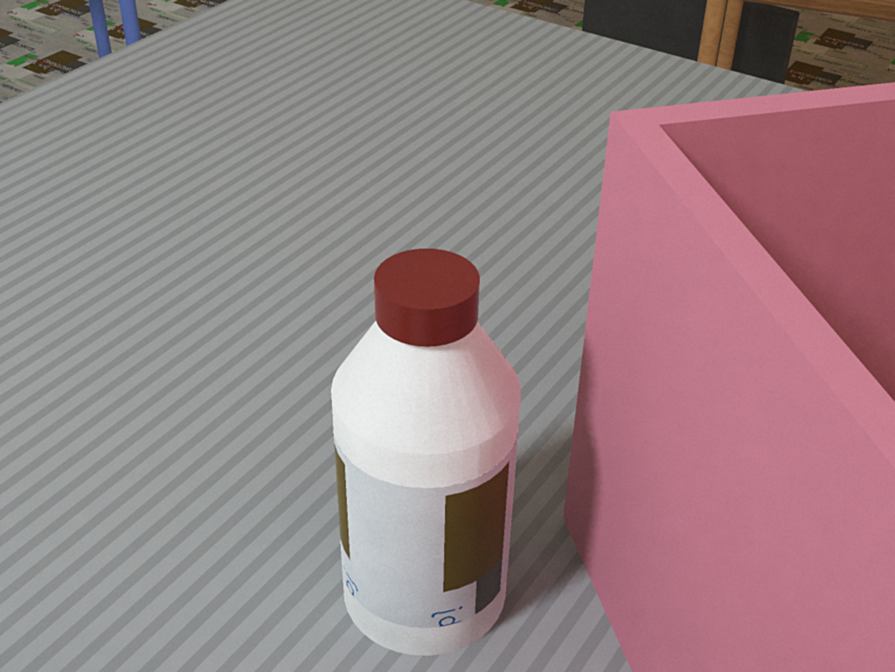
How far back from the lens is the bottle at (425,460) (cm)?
31.9

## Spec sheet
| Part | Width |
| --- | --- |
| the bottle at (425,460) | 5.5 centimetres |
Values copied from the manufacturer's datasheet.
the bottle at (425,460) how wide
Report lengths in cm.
5.5

